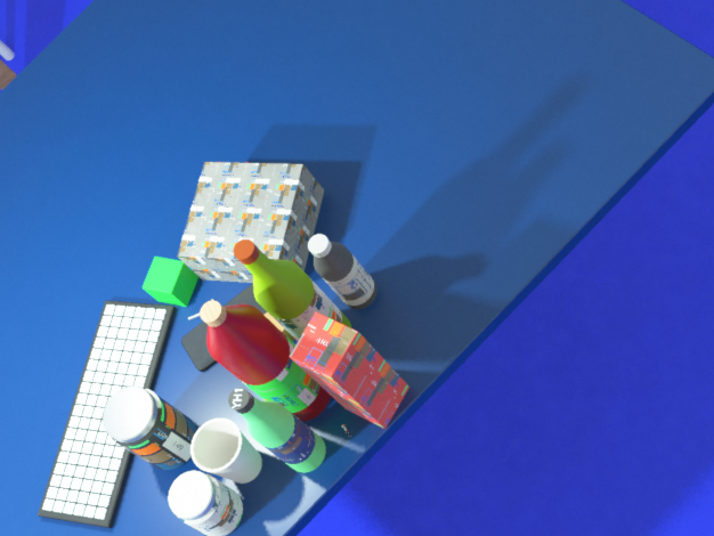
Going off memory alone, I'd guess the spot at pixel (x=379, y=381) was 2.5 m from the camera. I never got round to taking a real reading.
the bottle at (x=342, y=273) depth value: 1.92 m
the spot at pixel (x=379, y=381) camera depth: 1.85 m
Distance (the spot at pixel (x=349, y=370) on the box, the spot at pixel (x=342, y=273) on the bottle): 0.19 m
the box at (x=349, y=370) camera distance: 1.78 m
